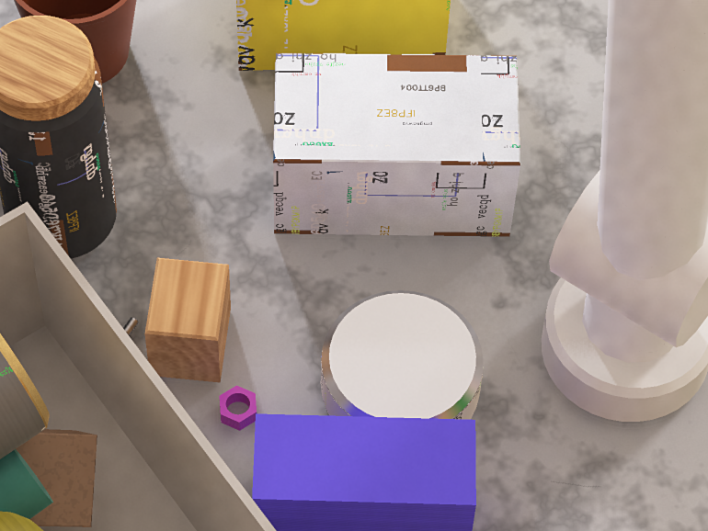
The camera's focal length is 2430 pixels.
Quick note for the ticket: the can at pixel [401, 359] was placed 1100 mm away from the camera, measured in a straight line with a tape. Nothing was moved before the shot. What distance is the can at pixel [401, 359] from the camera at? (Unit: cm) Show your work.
Distance from the camera = 110.0 cm (as stated)
No estimate is needed, so the answer is 110.0 cm.
